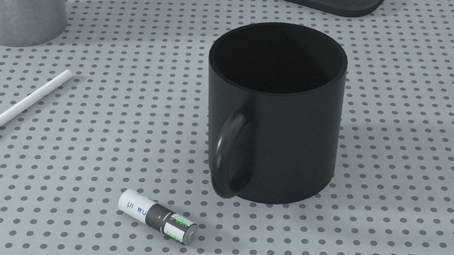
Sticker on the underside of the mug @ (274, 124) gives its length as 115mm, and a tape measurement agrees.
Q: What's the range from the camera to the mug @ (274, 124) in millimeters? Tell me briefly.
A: 471mm.
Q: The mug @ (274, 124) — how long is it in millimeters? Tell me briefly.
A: 115mm end to end.
